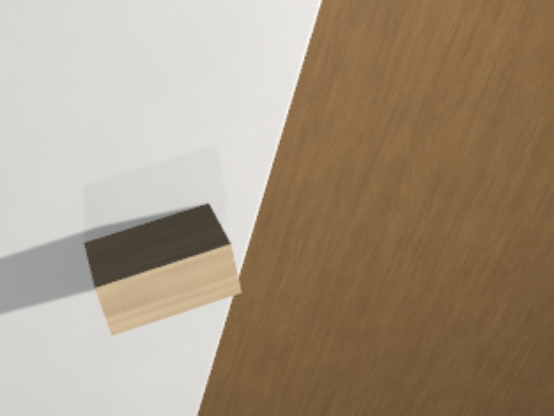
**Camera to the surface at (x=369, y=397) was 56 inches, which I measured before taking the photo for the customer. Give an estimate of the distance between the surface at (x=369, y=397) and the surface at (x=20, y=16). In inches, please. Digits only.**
52.6

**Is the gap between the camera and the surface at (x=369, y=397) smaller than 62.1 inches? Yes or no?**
Yes.

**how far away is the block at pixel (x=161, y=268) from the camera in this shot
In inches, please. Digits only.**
7.5

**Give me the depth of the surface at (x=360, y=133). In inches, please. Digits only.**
43.8

